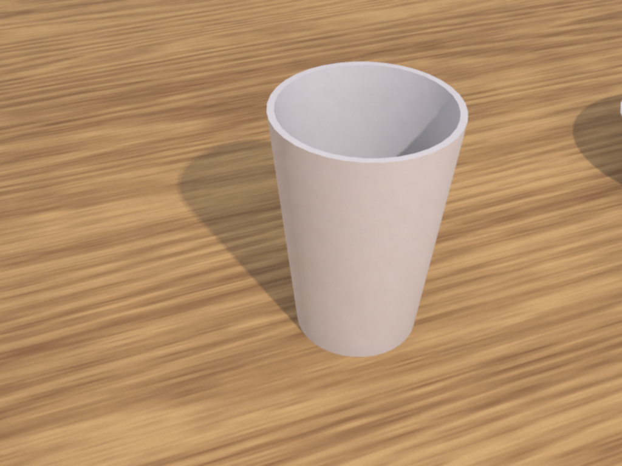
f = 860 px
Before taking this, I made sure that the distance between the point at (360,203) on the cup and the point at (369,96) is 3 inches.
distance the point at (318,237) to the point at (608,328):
6 inches.
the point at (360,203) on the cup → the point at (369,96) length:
3 inches.
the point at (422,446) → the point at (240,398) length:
3 inches.
